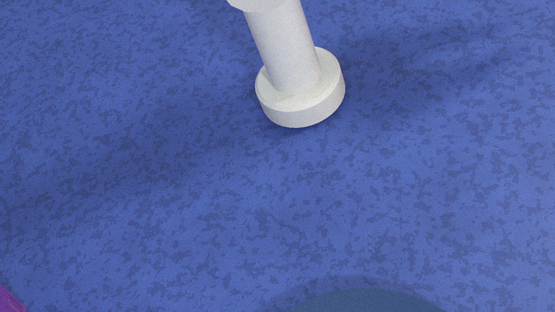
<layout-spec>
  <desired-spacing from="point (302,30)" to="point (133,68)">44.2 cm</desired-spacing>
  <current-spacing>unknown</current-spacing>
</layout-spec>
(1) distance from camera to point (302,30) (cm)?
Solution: 75.8 cm.
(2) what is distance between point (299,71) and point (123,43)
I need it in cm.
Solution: 30.9 cm.
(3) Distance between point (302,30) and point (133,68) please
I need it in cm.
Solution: 28.6 cm.
